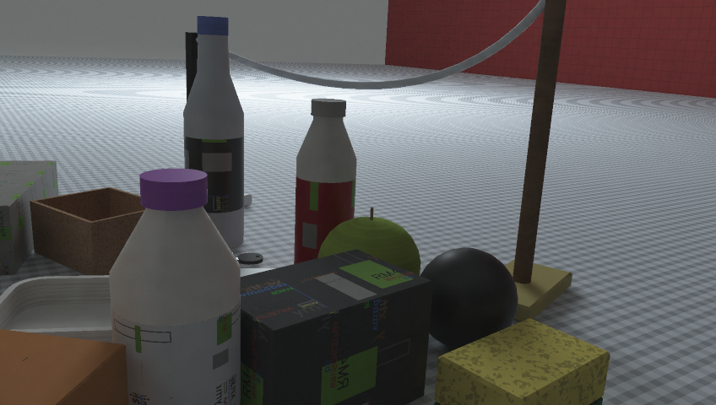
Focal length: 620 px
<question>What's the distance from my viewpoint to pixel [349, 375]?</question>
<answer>340 mm.</answer>
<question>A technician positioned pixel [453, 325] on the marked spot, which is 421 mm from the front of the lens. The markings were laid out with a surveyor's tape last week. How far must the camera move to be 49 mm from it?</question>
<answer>372 mm.</answer>
